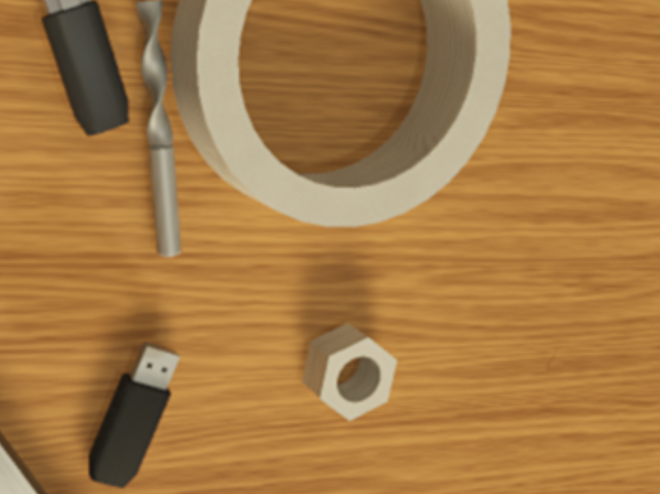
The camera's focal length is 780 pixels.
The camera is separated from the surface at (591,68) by 30 centimeters.
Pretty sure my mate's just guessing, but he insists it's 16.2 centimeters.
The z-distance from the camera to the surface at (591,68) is 30 centimeters.
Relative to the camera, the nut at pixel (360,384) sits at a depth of 28.3 centimeters.
